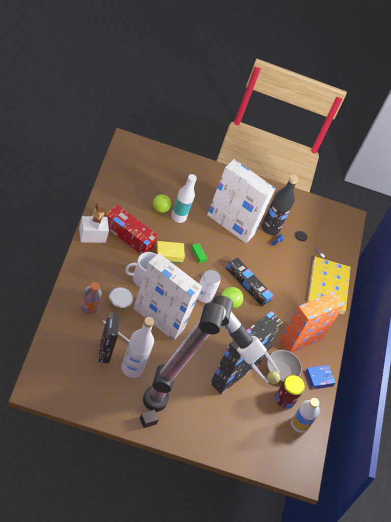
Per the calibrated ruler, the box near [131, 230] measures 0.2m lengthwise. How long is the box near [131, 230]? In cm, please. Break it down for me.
True size ≈ 20.0 cm, as given
So the length is 20.0 cm.
